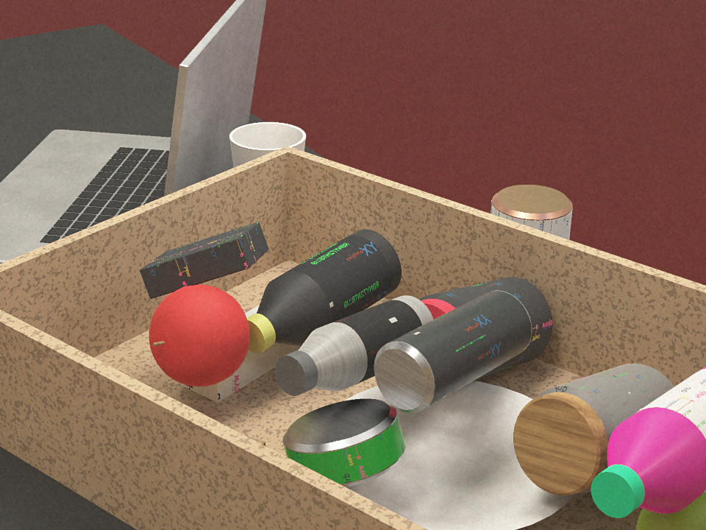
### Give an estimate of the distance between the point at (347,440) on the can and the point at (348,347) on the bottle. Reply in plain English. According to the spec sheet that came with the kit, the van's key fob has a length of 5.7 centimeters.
Straight-line distance, the point at (347,440) on the can to the point at (348,347) on the bottle: 7.6 centimeters.

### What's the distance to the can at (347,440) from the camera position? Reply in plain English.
The can at (347,440) sits 90.3 centimeters from the camera.

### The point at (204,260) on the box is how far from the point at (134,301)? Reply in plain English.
The straight-line distance between the point at (204,260) on the box and the point at (134,301) is 15.6 centimeters.

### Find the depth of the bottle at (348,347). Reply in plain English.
The depth of the bottle at (348,347) is 94.8 centimeters.

